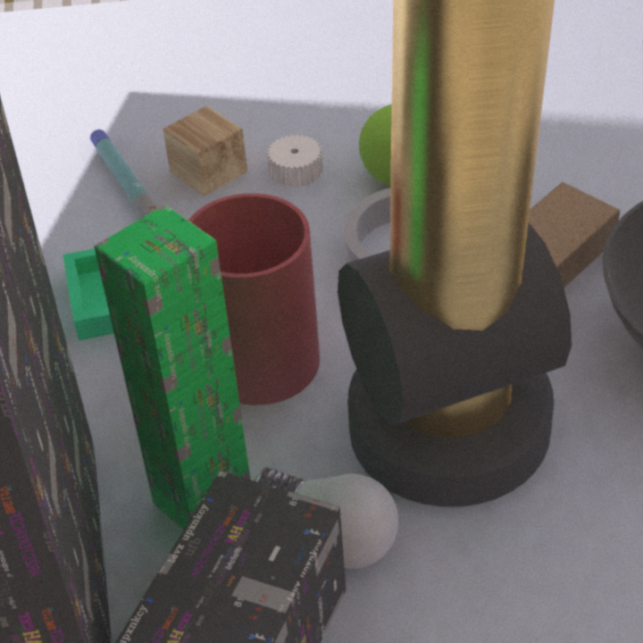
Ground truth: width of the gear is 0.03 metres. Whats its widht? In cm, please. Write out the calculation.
True size = 3.0 cm (as stated)
Answer: 3.0 cm
